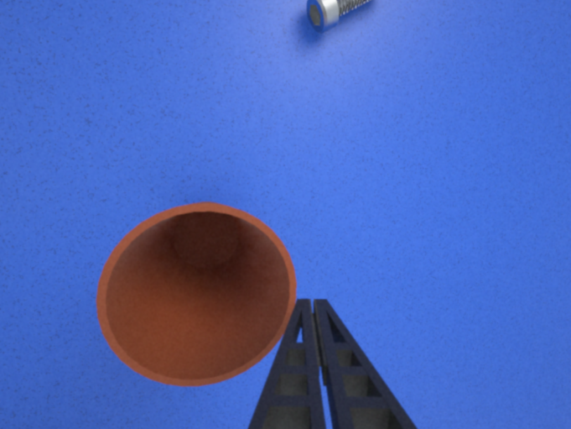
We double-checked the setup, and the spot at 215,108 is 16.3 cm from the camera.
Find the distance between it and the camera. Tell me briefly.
Depth: 16.3 cm.
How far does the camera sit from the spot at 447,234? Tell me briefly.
21.9 cm.
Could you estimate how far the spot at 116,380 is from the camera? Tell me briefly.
Depth: 17.2 cm.
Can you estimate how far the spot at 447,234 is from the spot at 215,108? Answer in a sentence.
It comes to 18.8 cm.
